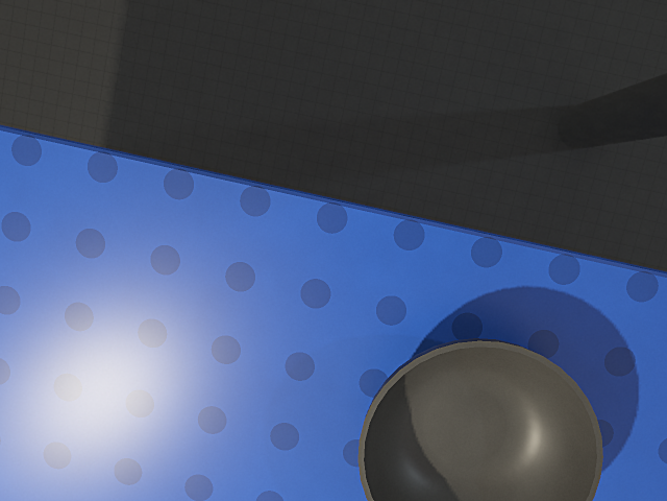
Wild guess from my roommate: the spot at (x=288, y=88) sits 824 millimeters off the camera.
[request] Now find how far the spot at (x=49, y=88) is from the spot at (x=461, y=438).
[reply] about 1177 millimeters
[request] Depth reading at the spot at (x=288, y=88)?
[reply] about 1130 millimeters
